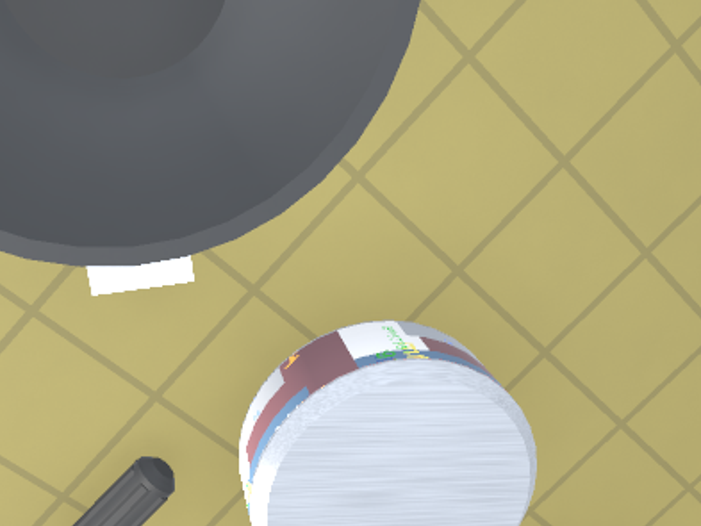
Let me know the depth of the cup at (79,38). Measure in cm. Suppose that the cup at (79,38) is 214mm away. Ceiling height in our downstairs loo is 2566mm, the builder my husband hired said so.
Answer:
21.4 cm
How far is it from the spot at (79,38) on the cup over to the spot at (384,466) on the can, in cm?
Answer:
15.3 cm
